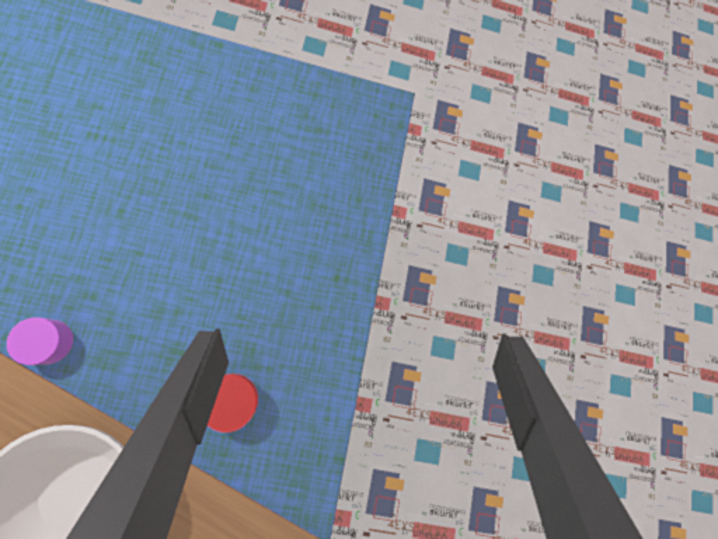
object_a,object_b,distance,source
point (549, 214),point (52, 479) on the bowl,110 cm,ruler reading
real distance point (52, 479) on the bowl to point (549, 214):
110 cm
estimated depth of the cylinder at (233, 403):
23.5 cm
